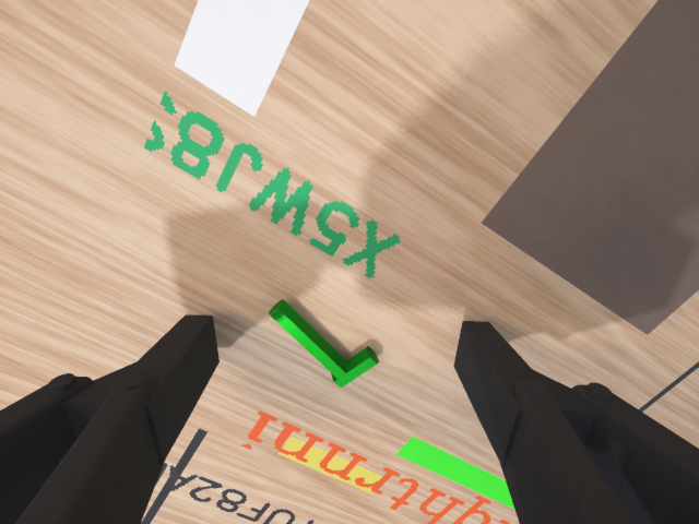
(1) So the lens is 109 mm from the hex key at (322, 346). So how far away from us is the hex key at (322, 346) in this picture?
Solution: 109 mm
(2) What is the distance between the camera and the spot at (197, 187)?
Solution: 95 mm
